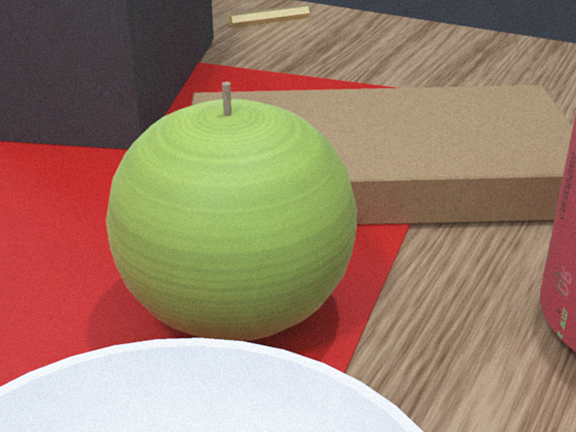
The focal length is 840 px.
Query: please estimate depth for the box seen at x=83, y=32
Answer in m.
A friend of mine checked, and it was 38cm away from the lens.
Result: 0.38 m
